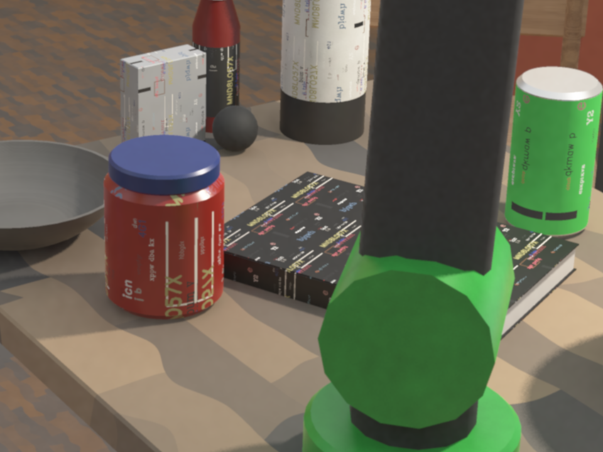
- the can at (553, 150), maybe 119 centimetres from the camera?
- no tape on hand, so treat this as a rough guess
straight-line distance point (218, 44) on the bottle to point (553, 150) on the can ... 33 centimetres
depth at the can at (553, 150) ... 134 centimetres
